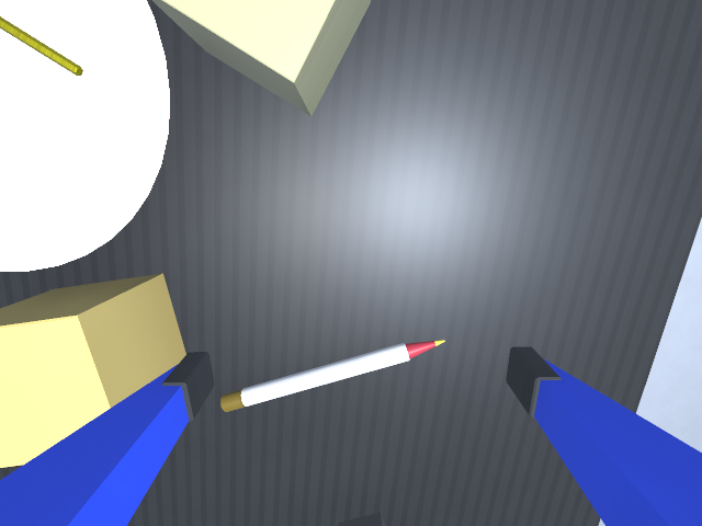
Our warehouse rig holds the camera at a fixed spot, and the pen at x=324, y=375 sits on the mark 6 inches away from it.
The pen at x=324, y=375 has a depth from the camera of 6 inches.
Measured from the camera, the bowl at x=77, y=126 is 5 inches away.
